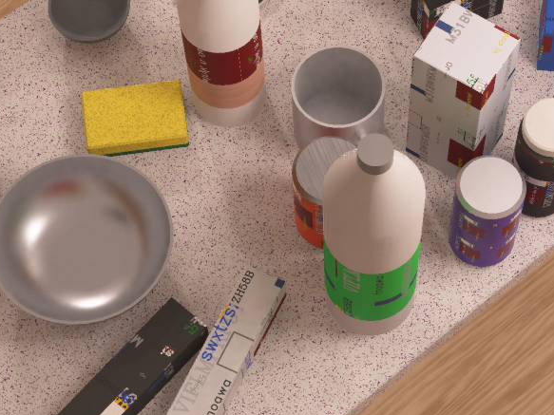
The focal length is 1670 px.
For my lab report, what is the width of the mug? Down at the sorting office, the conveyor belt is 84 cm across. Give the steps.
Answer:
Depth ≈ 166.9 cm
Opposite edges: (292, 98), (384, 92)
Apparent size = √((384 - 292)² + (98 - 92)²) = 92 px
Actual size = depth × apparent size / focal length = 166.9 × 92 / 1670 = 9.2 cm
